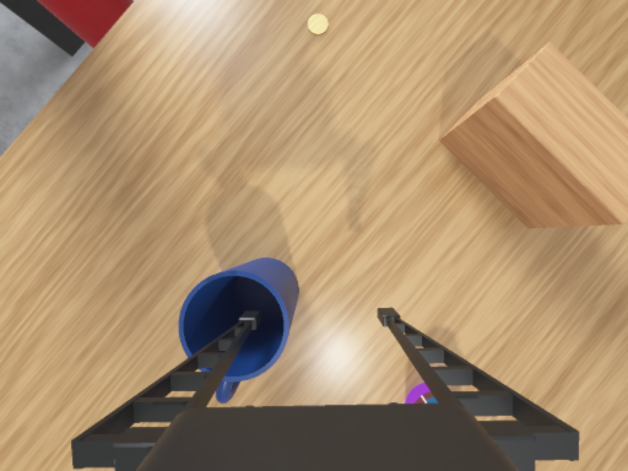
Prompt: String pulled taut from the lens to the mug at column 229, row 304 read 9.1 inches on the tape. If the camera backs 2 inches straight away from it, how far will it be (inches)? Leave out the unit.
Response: 11.1

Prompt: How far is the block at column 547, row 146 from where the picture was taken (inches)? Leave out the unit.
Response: 6.9

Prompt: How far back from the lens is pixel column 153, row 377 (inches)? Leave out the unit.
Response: 9.9

